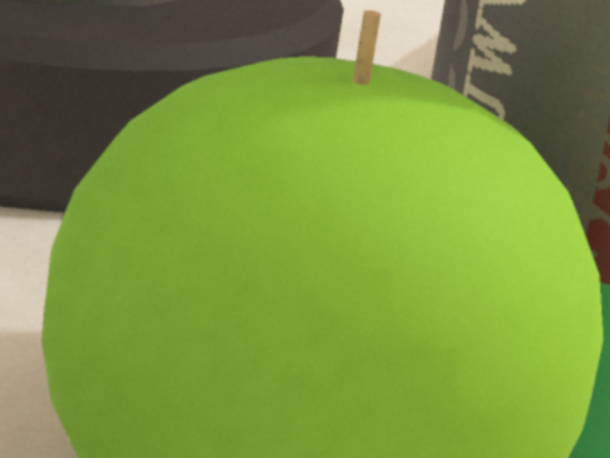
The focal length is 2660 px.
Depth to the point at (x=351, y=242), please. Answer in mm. 351 mm
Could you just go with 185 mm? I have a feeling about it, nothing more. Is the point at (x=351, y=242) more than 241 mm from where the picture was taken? yes
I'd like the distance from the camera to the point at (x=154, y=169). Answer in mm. 365 mm
